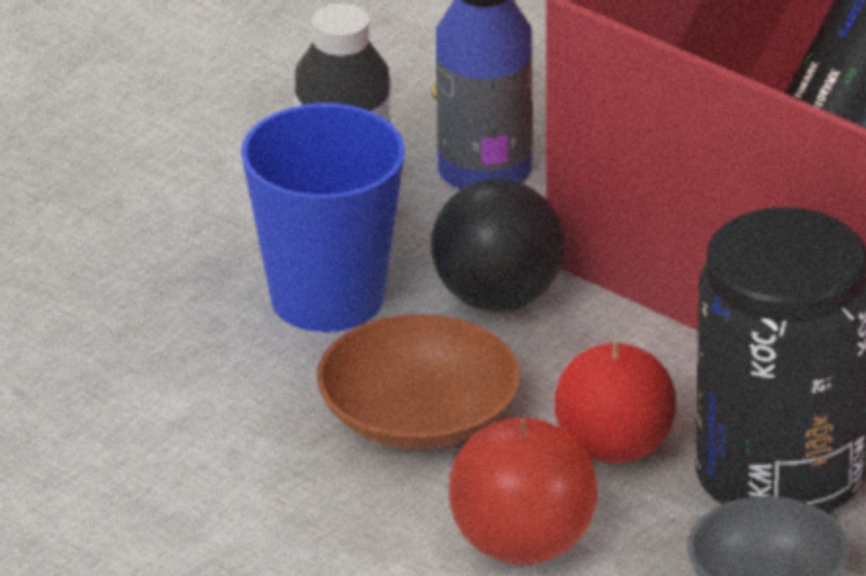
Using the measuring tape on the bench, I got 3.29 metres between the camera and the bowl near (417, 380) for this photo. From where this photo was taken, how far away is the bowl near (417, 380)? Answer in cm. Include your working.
Distance = 329.0 cm (as stated)
No estimate is needed, so the answer is 329.0 cm.
